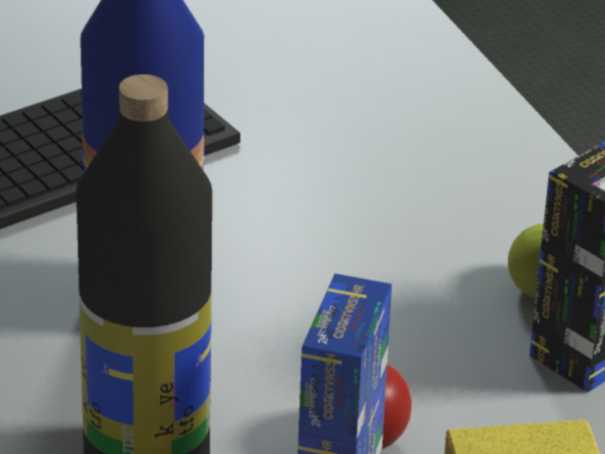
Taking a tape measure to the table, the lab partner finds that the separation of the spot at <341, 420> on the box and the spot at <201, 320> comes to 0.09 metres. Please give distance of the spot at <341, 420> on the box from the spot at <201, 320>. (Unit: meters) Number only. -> 0.09
